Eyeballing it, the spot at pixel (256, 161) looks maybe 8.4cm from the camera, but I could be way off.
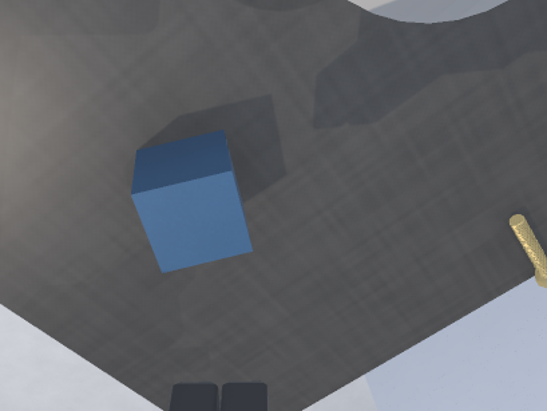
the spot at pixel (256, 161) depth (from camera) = 18.4cm
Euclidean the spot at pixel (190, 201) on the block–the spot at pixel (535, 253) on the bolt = 14.6cm
